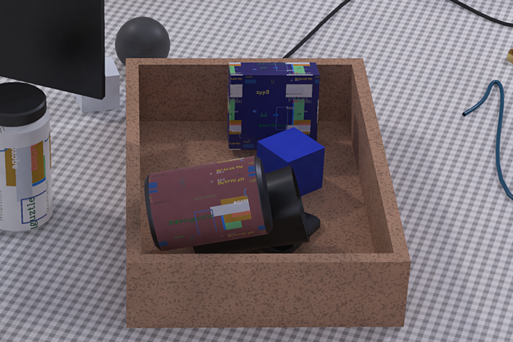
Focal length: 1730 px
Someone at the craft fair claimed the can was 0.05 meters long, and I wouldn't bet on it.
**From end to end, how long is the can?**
0.11 meters.

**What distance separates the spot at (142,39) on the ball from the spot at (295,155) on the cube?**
The distance is about 0.29 meters.

